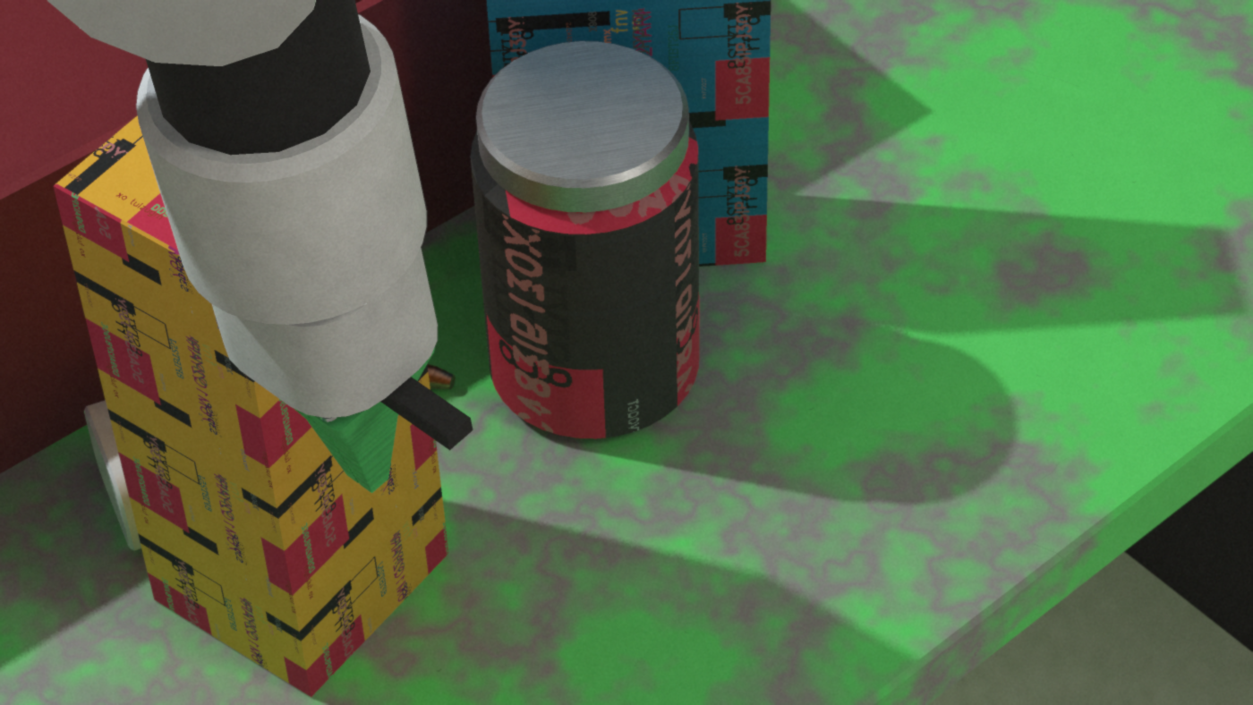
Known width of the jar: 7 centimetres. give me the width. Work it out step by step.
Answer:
True size ≈ 7.0 cm (as stated)
So the width is 7.0 cm.
